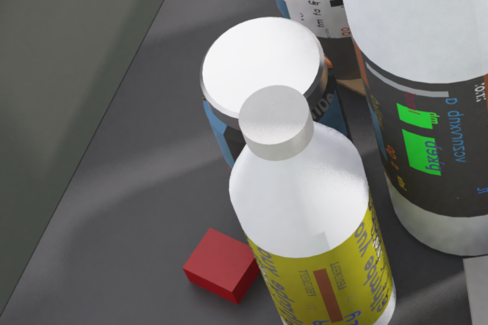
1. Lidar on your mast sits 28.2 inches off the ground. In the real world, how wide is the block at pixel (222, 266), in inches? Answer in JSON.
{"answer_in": 1.4}
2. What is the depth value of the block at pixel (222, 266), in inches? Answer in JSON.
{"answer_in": 28.5}
